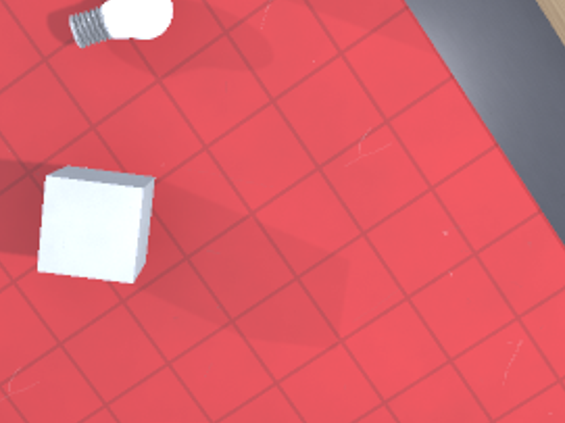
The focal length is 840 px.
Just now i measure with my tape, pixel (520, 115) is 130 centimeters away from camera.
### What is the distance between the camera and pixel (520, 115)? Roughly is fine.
130 centimeters

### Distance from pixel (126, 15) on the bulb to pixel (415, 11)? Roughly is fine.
94 centimeters

